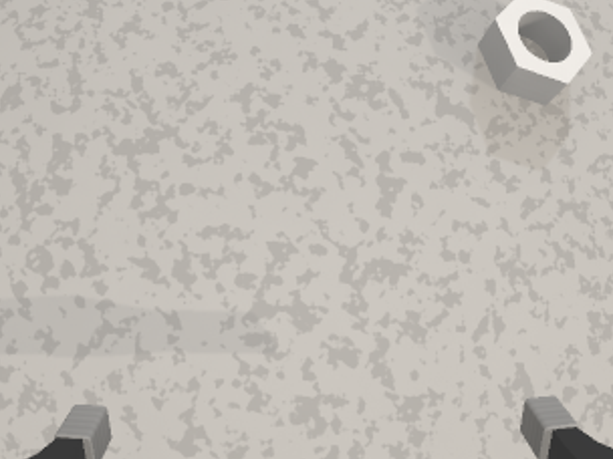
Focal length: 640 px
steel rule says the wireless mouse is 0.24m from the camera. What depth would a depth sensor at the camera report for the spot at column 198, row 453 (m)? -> 0.196m
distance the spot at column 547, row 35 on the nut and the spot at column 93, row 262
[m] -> 0.203m
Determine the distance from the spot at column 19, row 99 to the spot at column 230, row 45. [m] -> 0.084m
